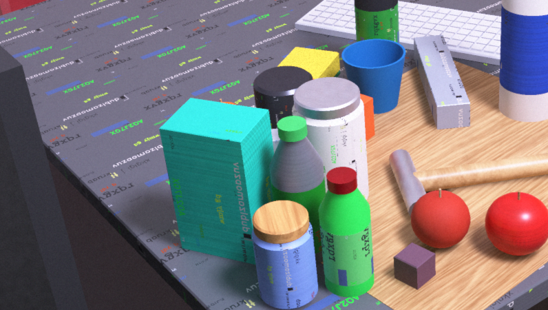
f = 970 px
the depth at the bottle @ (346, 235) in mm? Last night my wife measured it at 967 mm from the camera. 967
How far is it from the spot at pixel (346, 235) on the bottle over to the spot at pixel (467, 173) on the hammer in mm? 237
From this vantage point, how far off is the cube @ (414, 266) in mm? 994
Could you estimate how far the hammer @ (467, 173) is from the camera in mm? 1138
